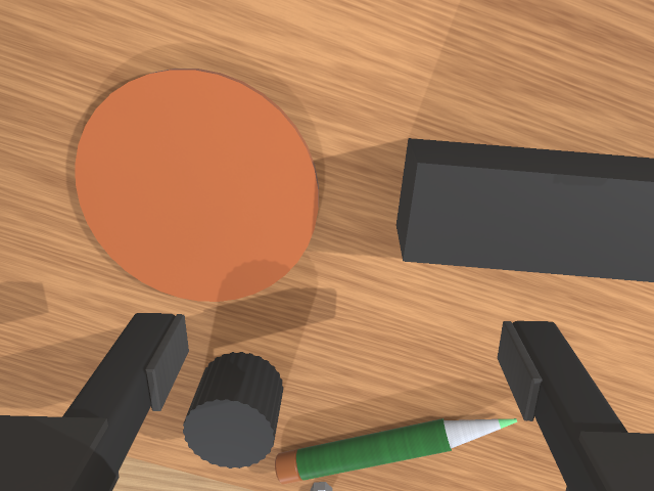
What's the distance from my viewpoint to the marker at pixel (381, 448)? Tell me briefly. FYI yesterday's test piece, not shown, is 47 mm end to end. The marker at pixel (381, 448) is at a depth of 224 mm.
